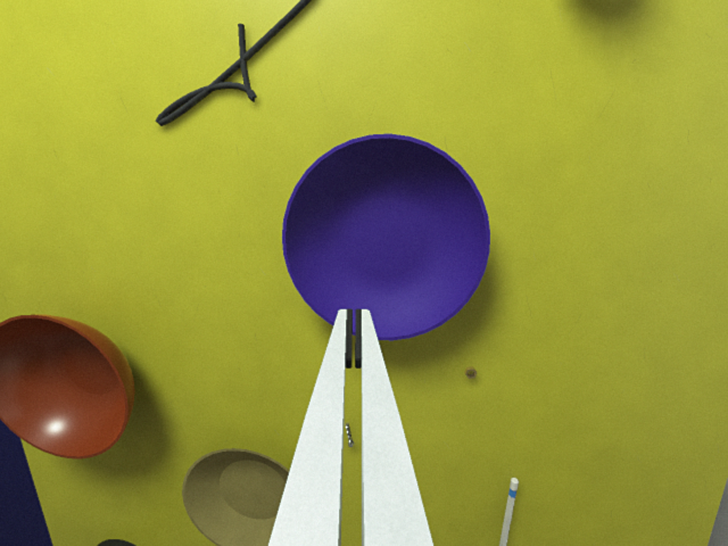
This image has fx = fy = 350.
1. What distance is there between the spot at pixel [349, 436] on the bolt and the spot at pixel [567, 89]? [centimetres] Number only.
37
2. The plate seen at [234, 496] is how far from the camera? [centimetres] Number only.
40.6
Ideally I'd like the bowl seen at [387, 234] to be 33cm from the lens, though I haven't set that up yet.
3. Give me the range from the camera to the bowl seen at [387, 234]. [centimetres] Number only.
31
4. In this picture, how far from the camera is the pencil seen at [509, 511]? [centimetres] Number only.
36.3
